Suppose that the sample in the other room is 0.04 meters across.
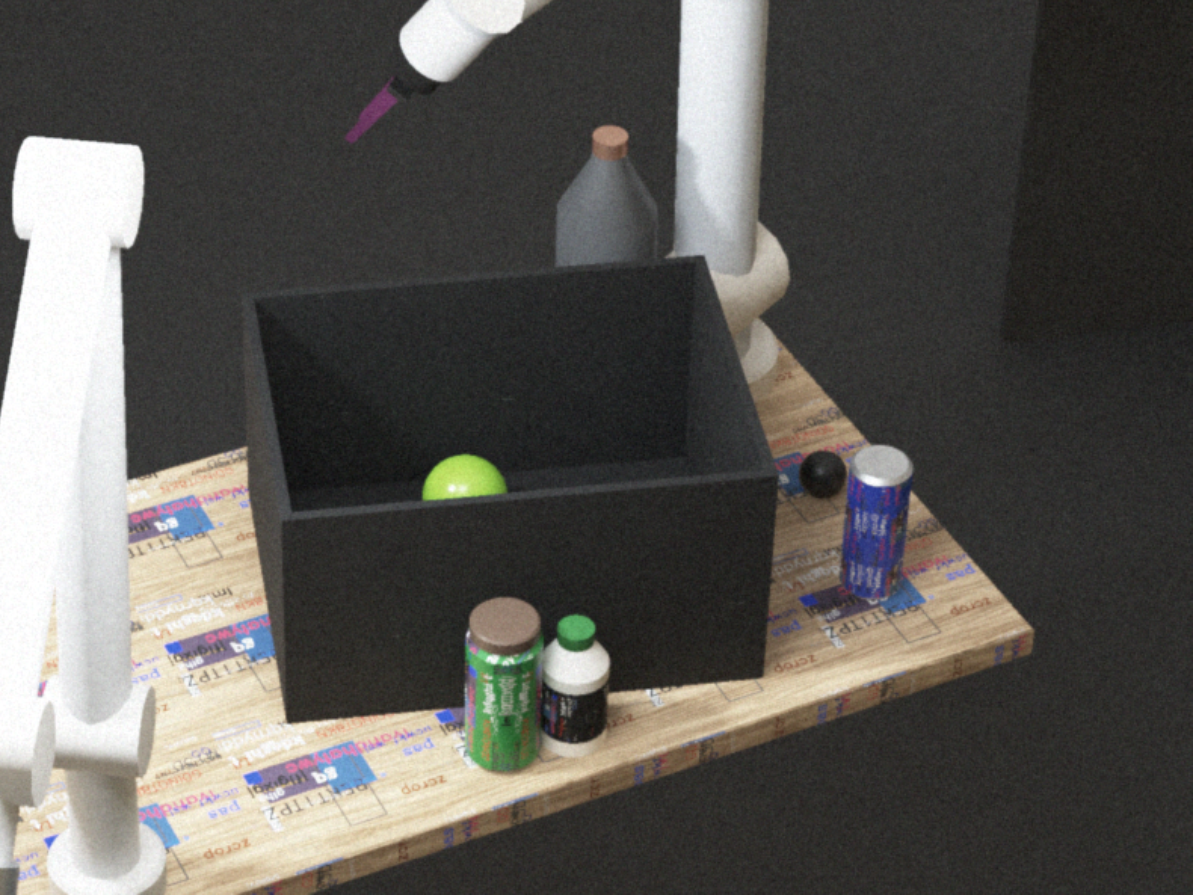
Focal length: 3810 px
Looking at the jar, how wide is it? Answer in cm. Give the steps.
Distance from the camera ~ 304.0 cm
Edges: (465, 684), (541, 684)
Apparent size = 541 - 465 = 76 px
Real size = distance from the camera * apparent size / focal length = 304.0 * 76 / 3810 = 6.1 cm
